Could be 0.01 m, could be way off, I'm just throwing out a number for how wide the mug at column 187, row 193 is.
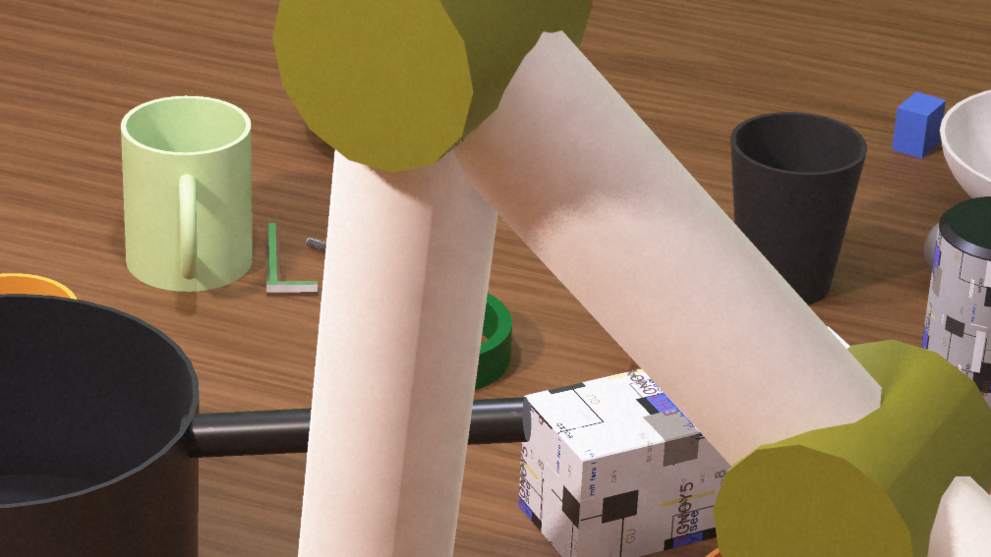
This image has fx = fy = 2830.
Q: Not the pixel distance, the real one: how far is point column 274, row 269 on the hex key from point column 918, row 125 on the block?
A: roughly 0.46 m
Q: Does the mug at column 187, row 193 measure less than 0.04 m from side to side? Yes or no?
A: No
